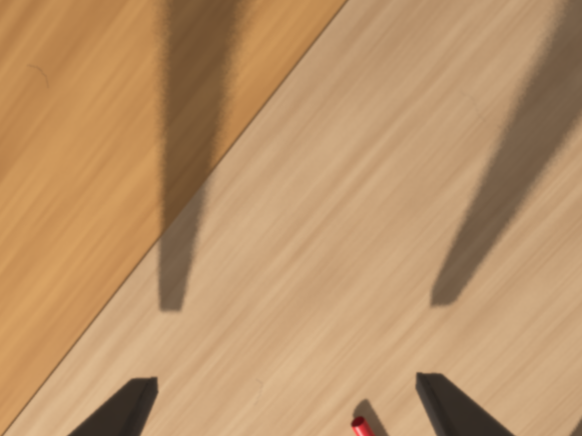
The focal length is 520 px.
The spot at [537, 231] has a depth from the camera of 14 cm.
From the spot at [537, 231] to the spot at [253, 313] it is 8 cm.
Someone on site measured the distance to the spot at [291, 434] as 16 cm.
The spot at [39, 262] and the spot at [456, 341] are 12.2 cm apart.
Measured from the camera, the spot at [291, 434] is 16 cm away.
